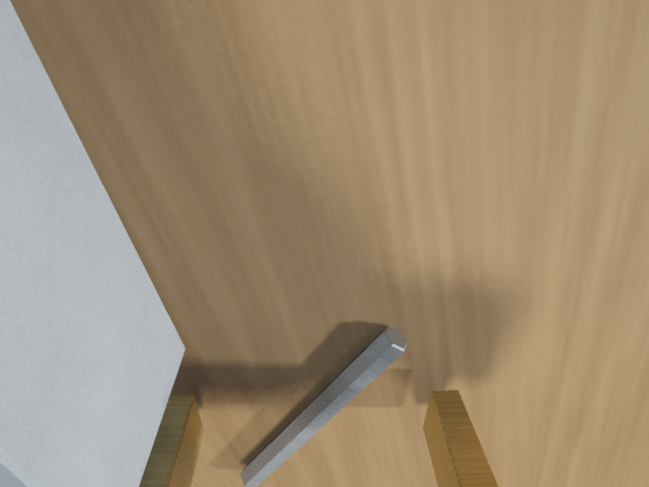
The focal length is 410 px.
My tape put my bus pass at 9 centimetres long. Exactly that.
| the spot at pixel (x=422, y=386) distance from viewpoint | 12 centimetres |
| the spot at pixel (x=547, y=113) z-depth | 8 centimetres |
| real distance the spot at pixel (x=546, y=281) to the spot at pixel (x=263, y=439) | 10 centimetres |
